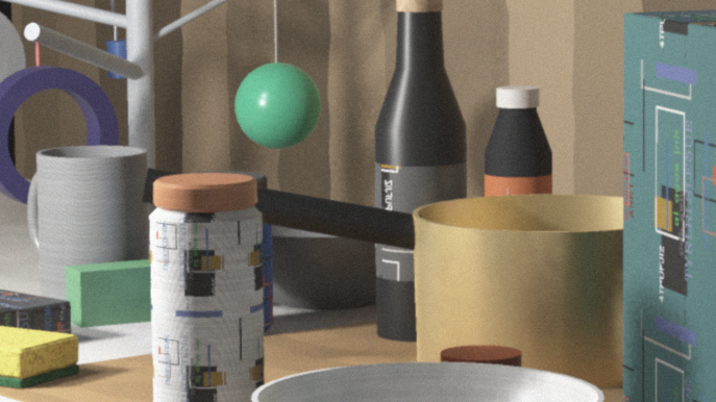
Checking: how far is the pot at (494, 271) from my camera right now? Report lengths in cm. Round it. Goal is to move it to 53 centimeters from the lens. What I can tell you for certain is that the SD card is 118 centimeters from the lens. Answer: 165 centimeters
